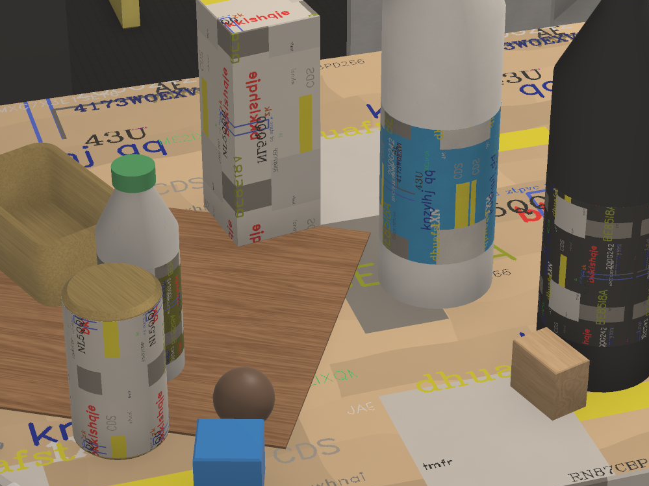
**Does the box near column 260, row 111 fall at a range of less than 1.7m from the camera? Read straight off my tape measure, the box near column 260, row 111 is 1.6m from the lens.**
Yes

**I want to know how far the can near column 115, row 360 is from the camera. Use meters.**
1.38

